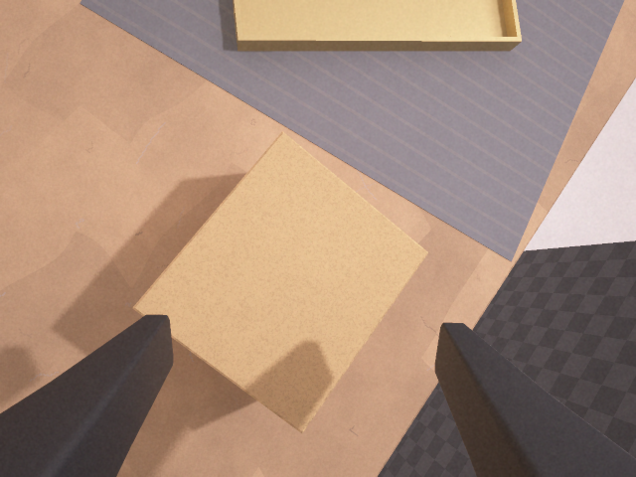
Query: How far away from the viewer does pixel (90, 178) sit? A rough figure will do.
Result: 21 centimeters
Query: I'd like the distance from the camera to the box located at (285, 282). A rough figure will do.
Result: 16 centimeters
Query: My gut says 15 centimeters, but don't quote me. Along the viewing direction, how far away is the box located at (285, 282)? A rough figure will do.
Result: 16 centimeters
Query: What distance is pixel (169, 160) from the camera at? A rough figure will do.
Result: 22 centimeters
